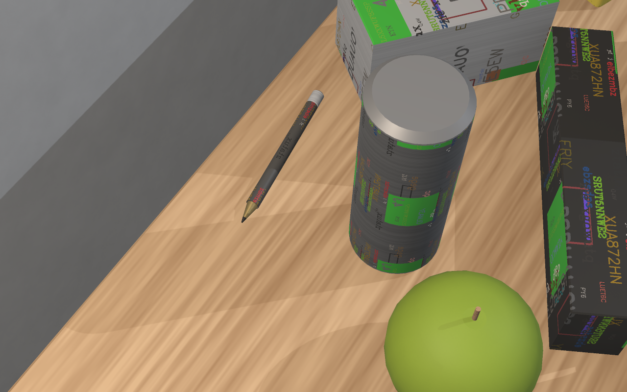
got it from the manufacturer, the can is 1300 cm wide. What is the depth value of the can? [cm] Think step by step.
1300 cm can't be right, so I'll go by the picture.
Physical span ≈ 5.1 cm
Endpoints: (356, 150), (457, 177)
Span in the image = sqrt((457 - 356)^2 + (177 - 150)^2) = 105 px
Focal length ≈ 920 px
Depth = focal length * physical span / span in the image = 920 * 5.1 / 105 = 44.7 cm
